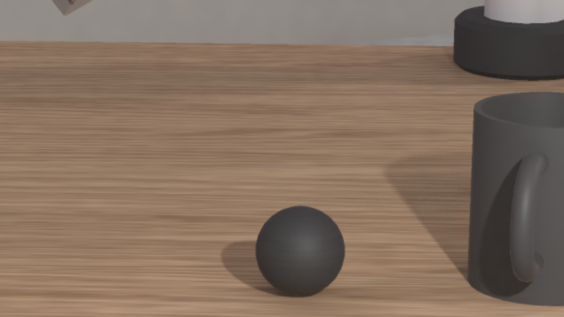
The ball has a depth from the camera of 34.6 inches.
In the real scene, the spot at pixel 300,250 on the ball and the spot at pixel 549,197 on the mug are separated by 4.3 inches, point to point.
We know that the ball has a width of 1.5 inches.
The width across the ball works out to 1.5 inches.
